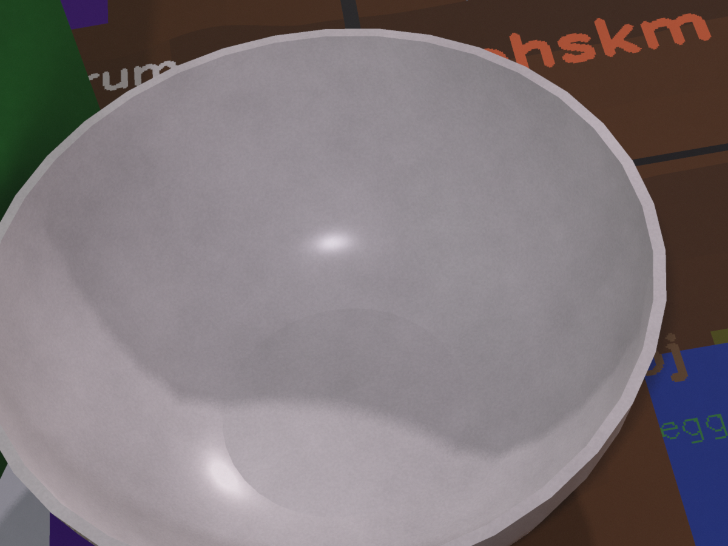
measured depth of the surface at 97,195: 40.3 centimeters
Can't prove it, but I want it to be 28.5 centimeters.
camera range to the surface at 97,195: 40.3 centimeters
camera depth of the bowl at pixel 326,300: 42.9 centimeters
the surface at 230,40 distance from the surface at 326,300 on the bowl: 12.8 centimeters
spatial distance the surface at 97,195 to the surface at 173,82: 3.8 centimeters
